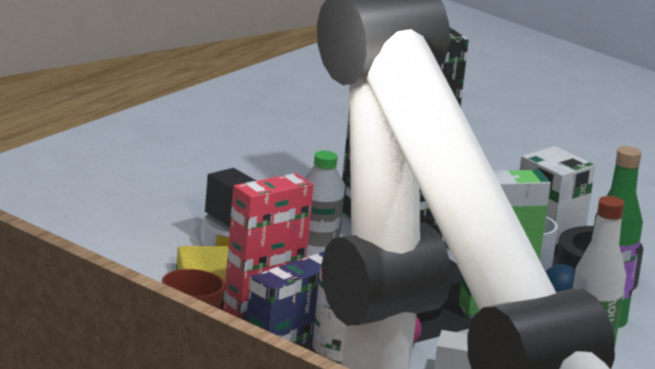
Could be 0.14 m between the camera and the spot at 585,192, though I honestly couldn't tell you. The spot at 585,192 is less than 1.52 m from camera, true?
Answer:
No
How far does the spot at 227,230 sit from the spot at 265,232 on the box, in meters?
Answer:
0.22
